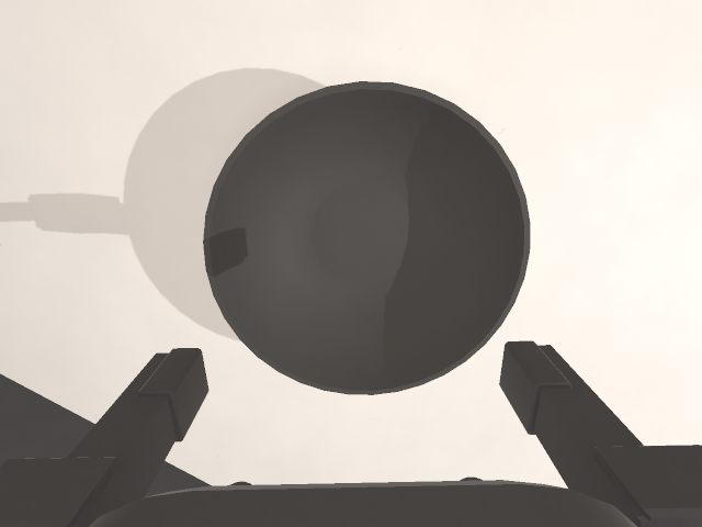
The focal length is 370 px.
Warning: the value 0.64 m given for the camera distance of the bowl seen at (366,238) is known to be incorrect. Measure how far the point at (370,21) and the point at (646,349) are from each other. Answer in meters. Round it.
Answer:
I get 0.28 m.
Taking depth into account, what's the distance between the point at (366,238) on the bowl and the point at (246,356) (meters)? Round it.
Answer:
Roughly 0.12 m in a straight line.
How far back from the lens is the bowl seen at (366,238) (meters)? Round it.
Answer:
About 0.23 m from the camera.
